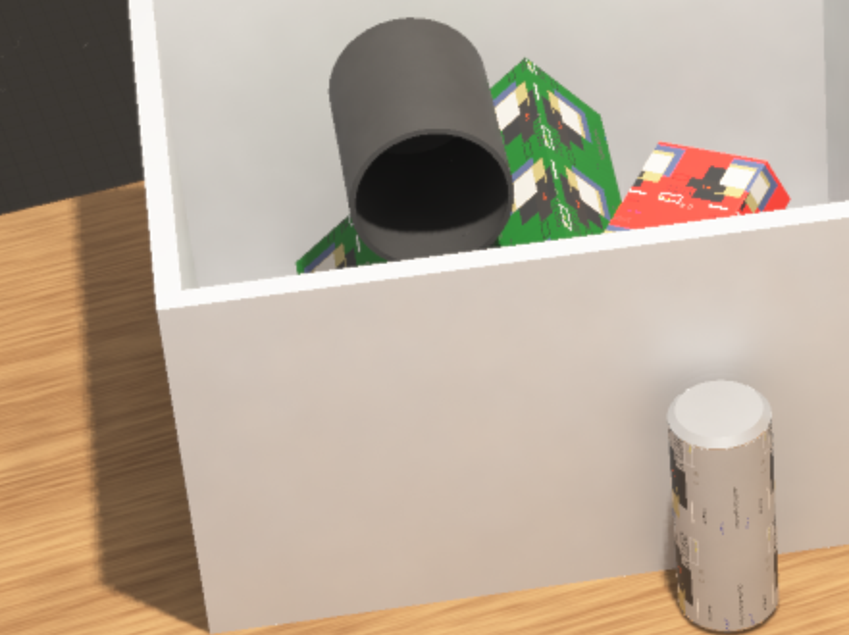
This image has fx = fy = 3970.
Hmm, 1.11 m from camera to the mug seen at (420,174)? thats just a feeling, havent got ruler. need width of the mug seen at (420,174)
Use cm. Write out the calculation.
Depth ≈ 203.4 cm
Endpoints: (339, 153), (498, 124)
Size in the image = √((498 - 339)² + (153 - 124)²) = 162 px
Actual size = depth · size in the image / focal length = 203.4 · 162 / 3970 = 8.3 cm
